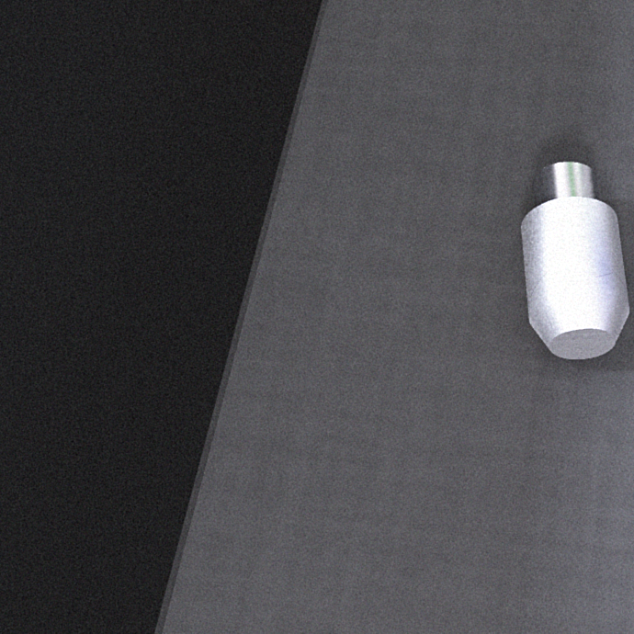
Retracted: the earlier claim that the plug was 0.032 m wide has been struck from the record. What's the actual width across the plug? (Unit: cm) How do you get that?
Depth ≈ 27.2 cm
Endpoints: (525, 263), (621, 255)
Span in the image = √((621 - 525)² + (263 - 255)²) = 96 px
Focal length ≈ 1280 px
Actual span = depth · span in the image / focal length = 27.2 · 96 / 1280 = 2.0 cm
